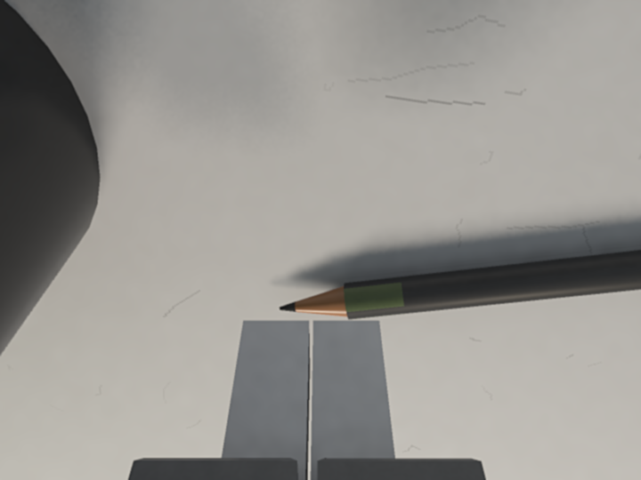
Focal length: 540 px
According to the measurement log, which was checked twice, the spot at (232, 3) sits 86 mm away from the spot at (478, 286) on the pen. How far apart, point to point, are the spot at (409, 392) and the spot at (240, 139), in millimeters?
98
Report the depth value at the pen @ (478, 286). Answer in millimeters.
135
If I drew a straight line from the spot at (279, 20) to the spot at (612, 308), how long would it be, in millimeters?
115
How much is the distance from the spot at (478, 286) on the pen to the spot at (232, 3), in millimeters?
86
